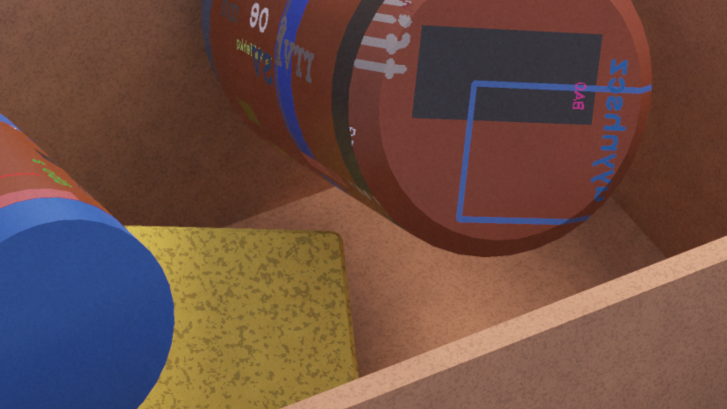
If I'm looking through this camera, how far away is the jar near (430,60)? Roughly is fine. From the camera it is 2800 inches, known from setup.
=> It looks closer to 32 inches, so I'd double-check that 2800 inches.
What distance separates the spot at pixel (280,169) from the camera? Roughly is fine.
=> Its depth is about 39 inches.
